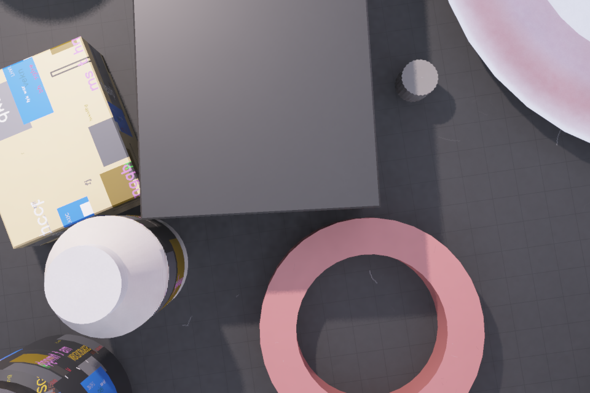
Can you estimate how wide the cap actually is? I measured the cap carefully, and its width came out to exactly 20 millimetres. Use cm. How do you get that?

Real span ≈ 2.0 cm (your figure)
So the width is 2.0 cm.
